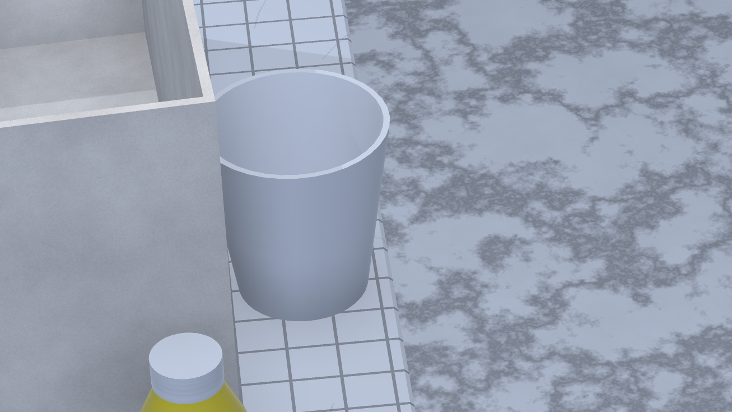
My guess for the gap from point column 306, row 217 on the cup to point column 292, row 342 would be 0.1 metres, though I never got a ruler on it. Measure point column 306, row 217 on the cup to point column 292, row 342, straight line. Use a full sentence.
The 3D distance between point column 306, row 217 on the cup and point column 292, row 342 comes to 0.07 metres.
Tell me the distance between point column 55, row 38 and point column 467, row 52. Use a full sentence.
As the crow flies, point column 55, row 38 to point column 467, row 52 is 1.53 metres.
